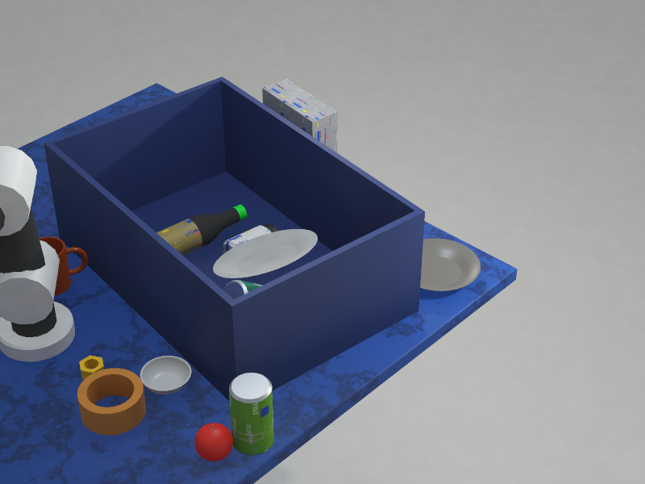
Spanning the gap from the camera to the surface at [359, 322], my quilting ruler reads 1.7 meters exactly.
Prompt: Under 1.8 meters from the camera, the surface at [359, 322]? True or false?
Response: true

